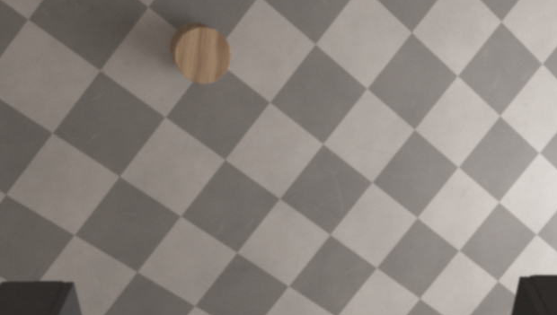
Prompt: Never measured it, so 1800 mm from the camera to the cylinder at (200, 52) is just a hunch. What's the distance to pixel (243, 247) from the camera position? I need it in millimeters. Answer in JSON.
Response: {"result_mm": 440}

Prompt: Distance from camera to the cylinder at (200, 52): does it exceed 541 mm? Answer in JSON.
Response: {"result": false}

